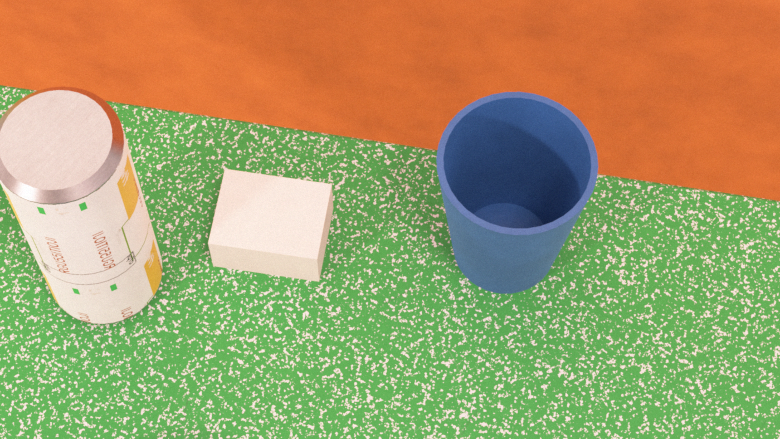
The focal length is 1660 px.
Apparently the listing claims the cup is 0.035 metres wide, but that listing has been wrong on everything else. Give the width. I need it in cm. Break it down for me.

Distance from the camera ≈ 70.4 cm
Opposite edges: (437, 150), (573, 225)
Size in the image = √((573 - 437)² + (225 - 150)²) = 155 px
True size = distance from the camera × size in the image / focal length = 70.4 × 155 / 1660 = 6.6 cm
